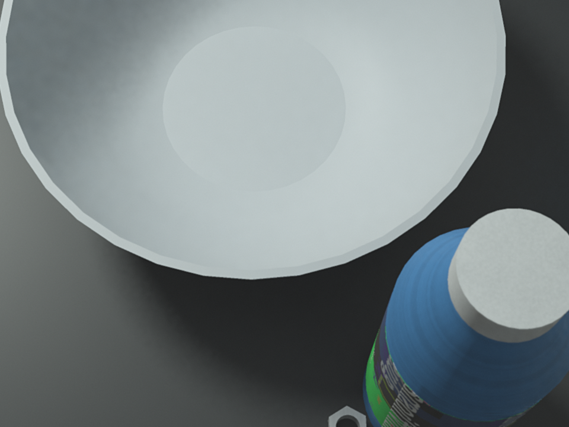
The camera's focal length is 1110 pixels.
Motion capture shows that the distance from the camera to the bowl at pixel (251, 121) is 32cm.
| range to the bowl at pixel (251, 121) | 32cm |
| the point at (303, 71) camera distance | 32.6cm |
